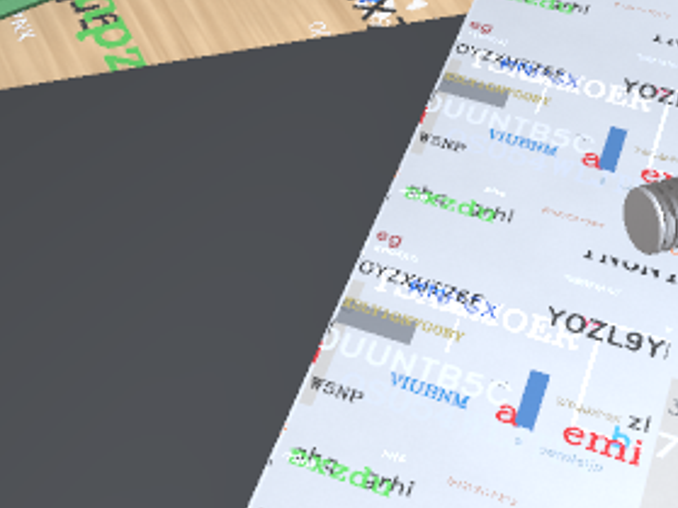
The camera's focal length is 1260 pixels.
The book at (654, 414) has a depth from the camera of 0.282 meters.
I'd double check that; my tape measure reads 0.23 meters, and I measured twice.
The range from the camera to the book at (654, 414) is 0.23 meters.
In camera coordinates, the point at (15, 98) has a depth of 0.295 meters.
